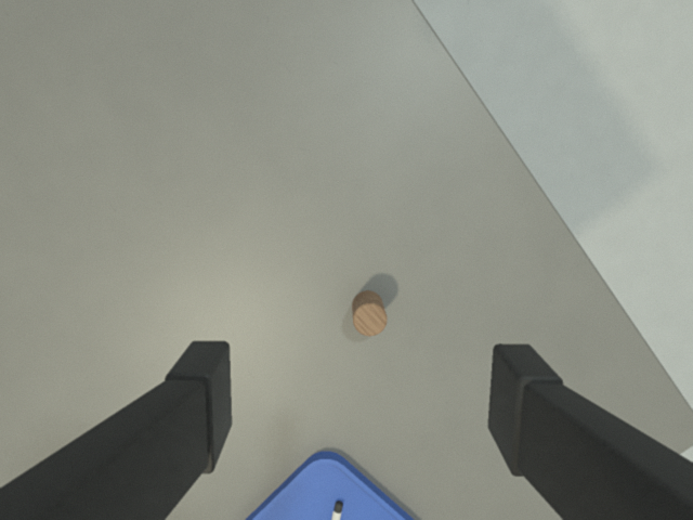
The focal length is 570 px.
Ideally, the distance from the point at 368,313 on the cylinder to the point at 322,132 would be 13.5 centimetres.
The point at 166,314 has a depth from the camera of 48.2 centimetres.
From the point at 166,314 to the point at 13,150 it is 17.9 centimetres.
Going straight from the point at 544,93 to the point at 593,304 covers 94.1 centimetres.
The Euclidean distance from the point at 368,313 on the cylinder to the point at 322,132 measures 15 centimetres.
